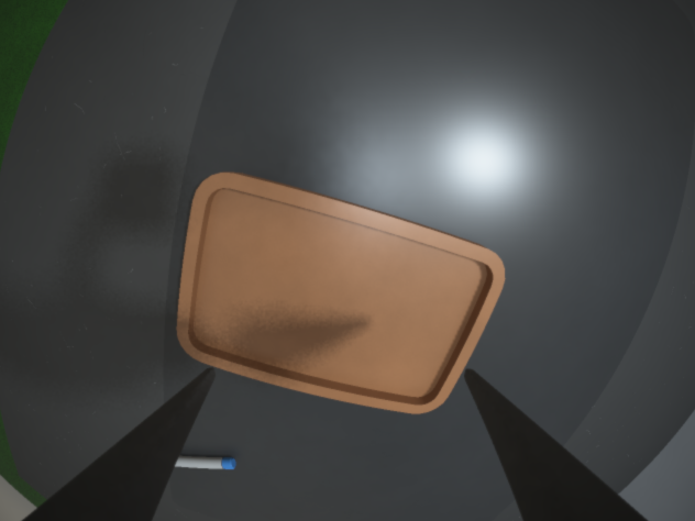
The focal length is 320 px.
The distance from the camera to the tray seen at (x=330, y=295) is 6.3 inches.
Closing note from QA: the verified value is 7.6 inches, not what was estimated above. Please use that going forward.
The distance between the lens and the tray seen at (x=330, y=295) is 7.6 inches.
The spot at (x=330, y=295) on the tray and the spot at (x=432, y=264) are 2.5 inches apart.
